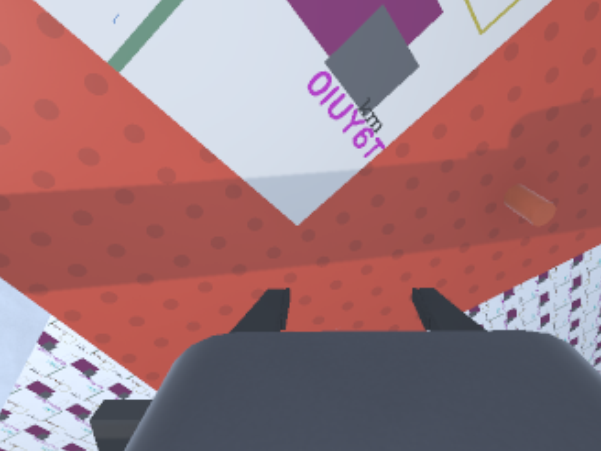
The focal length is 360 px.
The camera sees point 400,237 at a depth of 253 mm.
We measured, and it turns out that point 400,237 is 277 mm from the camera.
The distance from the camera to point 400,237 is 277 mm.
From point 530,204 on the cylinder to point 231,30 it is 228 mm.
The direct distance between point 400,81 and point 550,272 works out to 1944 mm.
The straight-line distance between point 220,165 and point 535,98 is 215 mm.
